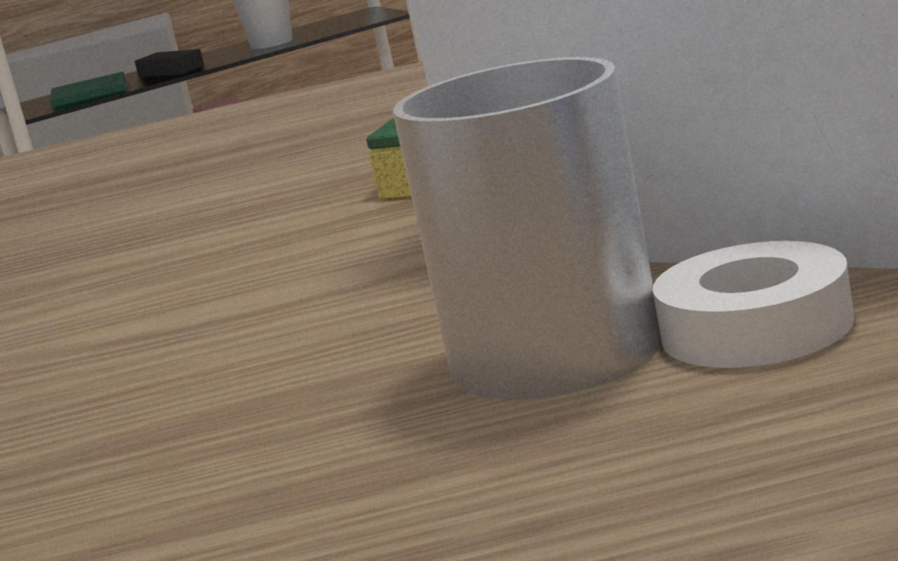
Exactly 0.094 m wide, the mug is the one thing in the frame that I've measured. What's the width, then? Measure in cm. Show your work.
Real size = 9.4 cm (as stated)
No estimate is needed, so the answer is 9.4 cm.
